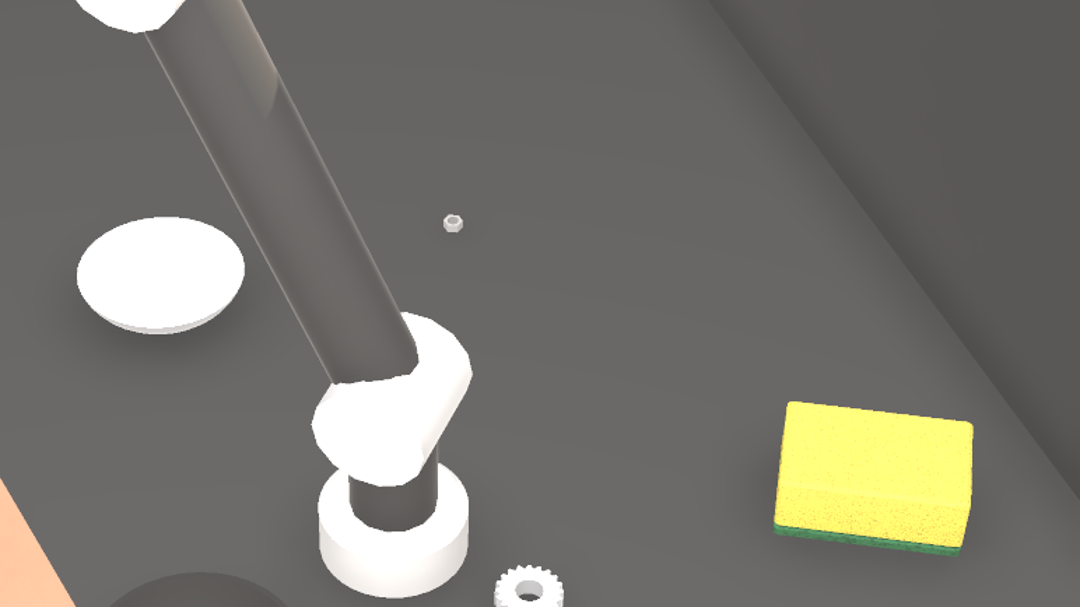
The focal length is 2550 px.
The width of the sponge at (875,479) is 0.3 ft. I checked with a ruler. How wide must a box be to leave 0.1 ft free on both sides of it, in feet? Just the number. 0.5
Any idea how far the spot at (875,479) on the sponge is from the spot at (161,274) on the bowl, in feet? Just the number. 1.3
